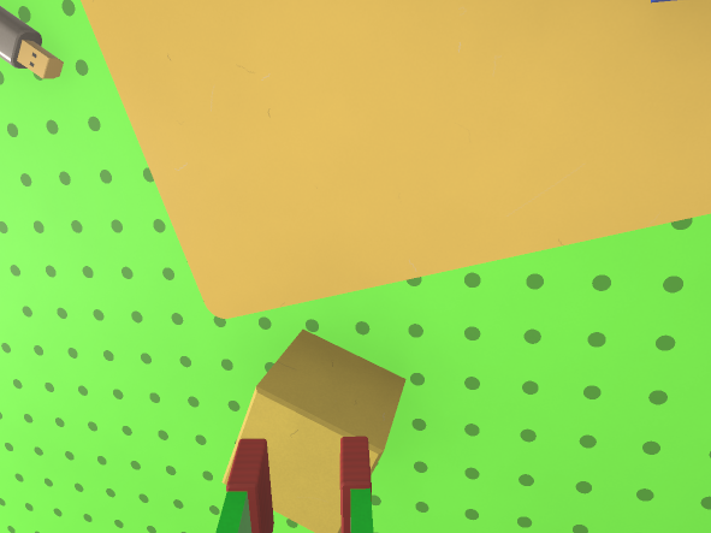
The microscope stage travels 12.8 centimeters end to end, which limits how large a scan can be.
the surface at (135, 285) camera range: 20.7 centimeters
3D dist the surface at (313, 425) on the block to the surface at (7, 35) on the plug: 17 centimeters
